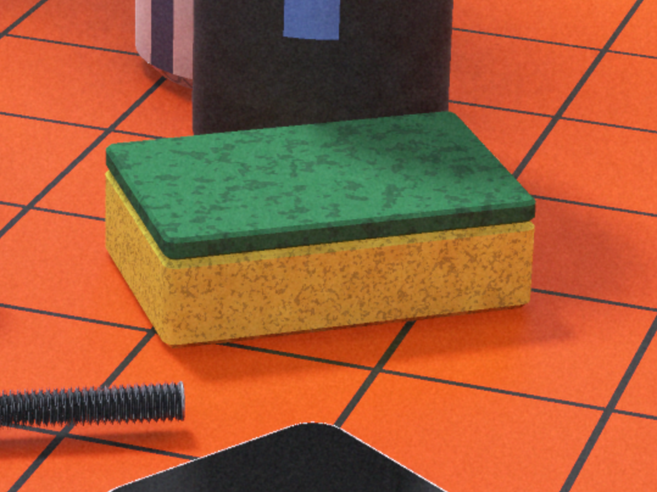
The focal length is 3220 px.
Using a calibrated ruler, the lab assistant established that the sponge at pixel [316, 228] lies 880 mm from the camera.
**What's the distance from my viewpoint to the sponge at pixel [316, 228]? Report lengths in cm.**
88 centimetres

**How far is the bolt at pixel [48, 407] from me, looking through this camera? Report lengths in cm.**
82.9 centimetres

